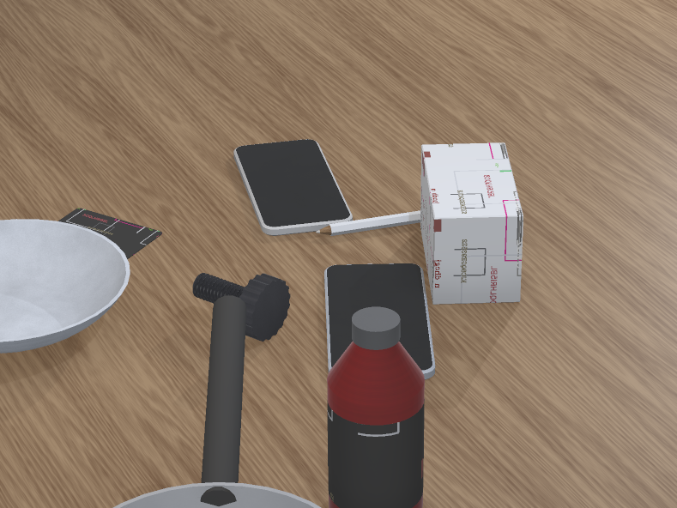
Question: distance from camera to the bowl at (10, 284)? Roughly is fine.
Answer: 159 cm

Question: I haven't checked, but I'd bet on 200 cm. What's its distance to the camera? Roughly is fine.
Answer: 159 cm

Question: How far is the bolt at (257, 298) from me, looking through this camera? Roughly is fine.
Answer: 150 cm

